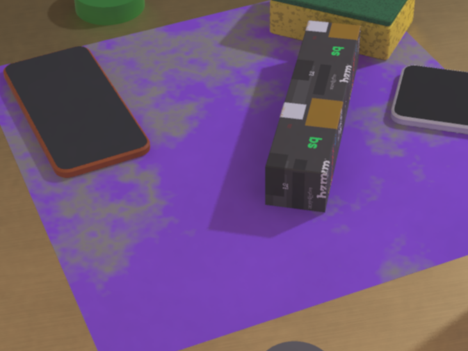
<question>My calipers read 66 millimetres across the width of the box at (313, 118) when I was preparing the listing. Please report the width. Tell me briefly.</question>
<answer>66 millimetres</answer>
